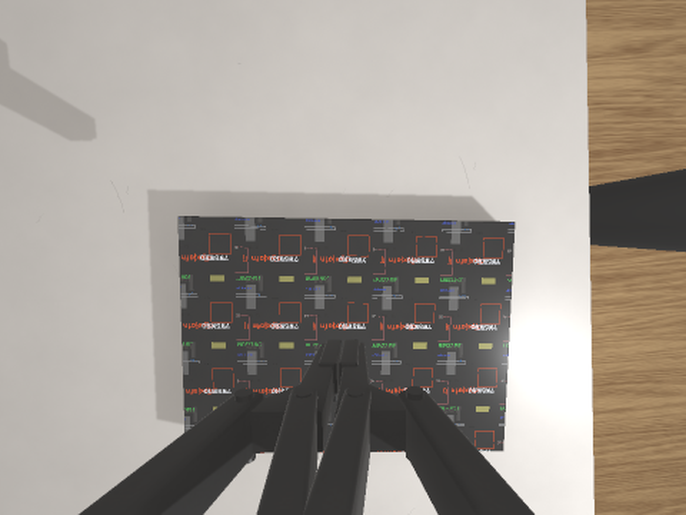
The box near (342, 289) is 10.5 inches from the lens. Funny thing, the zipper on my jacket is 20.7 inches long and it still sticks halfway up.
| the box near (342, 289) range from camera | 10.5 inches |
